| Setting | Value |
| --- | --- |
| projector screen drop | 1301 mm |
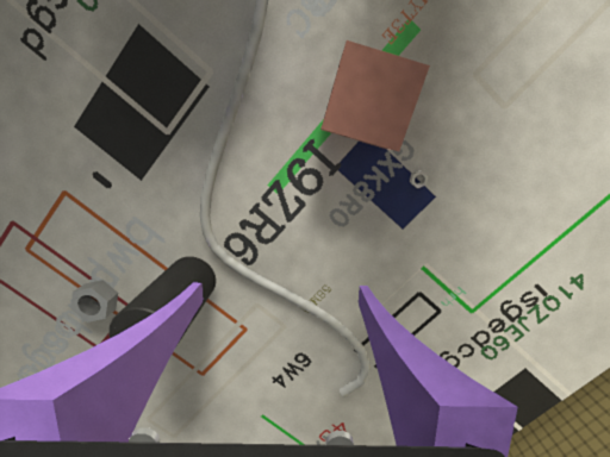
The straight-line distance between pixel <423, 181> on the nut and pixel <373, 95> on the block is 75 mm.
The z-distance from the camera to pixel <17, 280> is 249 mm.
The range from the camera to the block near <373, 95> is 164 mm.
